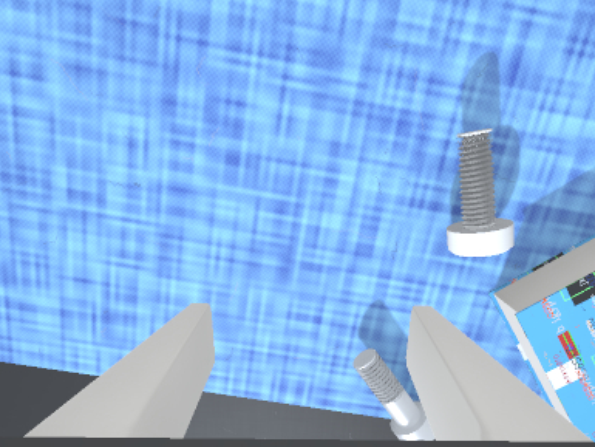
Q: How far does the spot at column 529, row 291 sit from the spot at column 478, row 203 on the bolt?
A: 57 mm
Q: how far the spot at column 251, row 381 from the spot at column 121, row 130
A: 154 mm
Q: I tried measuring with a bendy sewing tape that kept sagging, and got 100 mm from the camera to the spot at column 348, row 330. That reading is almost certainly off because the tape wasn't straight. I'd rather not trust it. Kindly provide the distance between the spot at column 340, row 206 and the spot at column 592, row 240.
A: 136 mm
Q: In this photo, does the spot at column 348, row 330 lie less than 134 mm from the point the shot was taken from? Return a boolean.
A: false
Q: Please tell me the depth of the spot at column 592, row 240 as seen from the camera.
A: 199 mm
